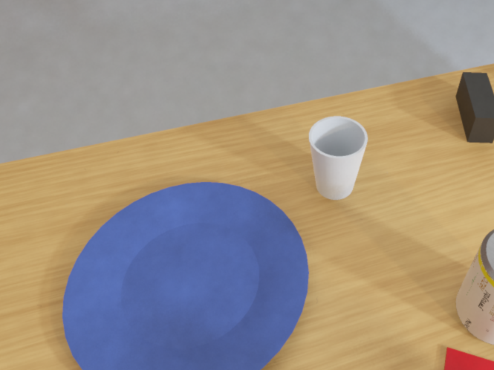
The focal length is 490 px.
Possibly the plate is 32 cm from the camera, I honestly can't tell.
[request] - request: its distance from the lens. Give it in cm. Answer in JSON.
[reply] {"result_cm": 52.1}
